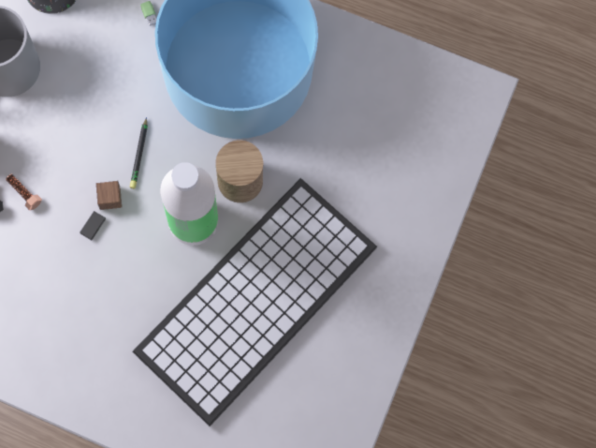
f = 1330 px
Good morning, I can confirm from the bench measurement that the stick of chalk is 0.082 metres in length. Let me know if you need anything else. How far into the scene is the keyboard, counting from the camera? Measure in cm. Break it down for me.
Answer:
Actual size ≈ 30.0 cm
Edge pixels: (170, 389), (340, 213)
Size in pixels = sqrt((340 - 170)^2 + (389 - 213)^2) = 245 px
Distance = focal length * actual size / size in pixels = 1330 * 30.0 / 245 = 162.9 cm
